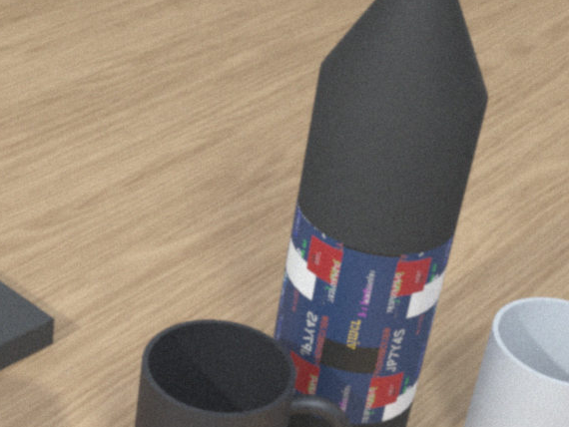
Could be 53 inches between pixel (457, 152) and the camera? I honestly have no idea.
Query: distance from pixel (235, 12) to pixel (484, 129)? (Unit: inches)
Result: Around 11.7 inches.
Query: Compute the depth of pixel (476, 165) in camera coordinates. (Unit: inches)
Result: Around 43.8 inches.
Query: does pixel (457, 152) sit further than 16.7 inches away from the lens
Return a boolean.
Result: True
